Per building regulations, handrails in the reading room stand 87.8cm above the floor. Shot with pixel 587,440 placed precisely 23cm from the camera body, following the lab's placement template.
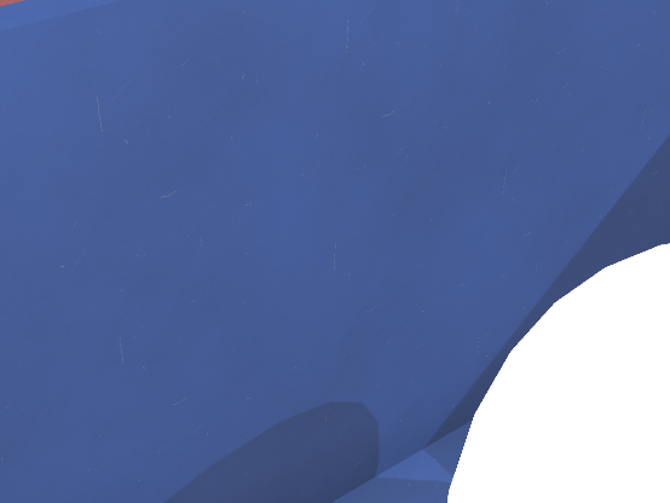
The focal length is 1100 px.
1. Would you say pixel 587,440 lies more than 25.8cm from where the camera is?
No
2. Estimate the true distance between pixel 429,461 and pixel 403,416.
Approx. 2.1cm
